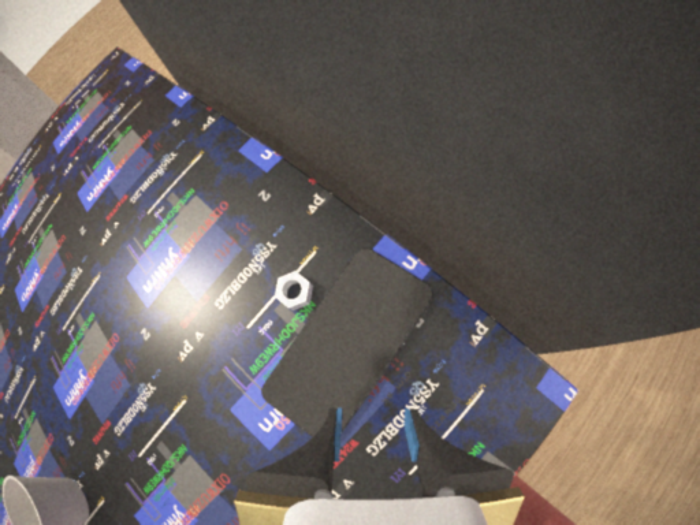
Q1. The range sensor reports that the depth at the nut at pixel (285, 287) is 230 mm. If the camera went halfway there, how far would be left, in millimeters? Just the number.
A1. 115

